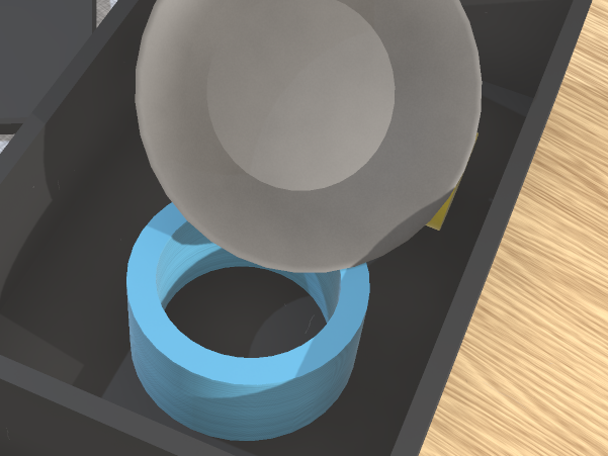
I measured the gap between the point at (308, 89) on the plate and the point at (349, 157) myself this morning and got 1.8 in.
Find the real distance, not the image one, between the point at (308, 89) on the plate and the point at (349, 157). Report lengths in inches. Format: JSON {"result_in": 1.8}
